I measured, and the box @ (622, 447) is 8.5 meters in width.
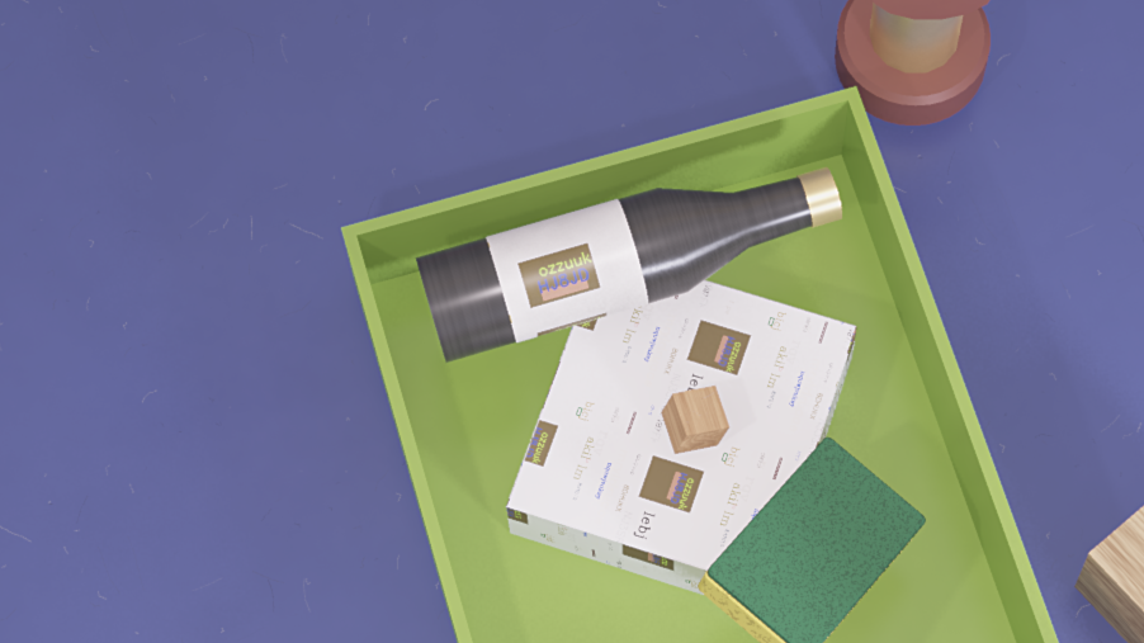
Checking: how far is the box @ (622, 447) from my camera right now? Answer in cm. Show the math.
8.5 meters can't be right, so I'll go by the picture.
Actual size ≈ 14.3 cm
Edge pixels: (550, 385), (797, 467)
Apparent size = √((797 - 550)² + (467 - 385)²) = 260 px
Focal length ≈ 3000 px
Distance = focal length · actual size / apparent size = 3000 · 14.3 / 260 = 165.0 cm
